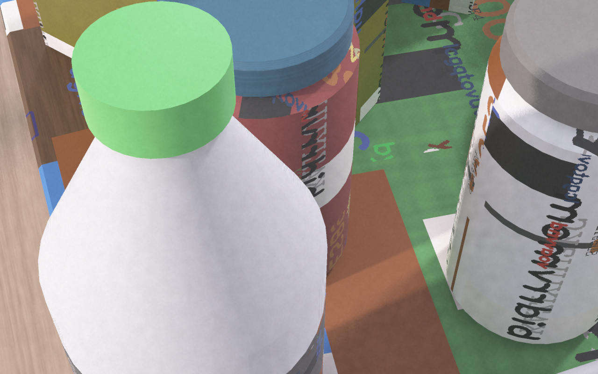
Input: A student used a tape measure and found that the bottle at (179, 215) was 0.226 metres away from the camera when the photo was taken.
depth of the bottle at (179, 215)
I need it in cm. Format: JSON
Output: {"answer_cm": 22.6}
